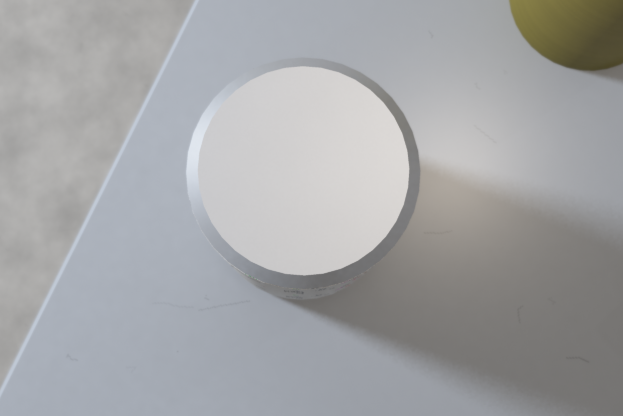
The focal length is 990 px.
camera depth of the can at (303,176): 12 inches
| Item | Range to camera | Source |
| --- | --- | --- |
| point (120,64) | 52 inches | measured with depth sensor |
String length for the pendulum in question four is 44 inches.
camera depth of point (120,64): 52 inches
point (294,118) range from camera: 12 inches
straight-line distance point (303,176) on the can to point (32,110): 42 inches
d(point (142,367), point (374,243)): 6 inches
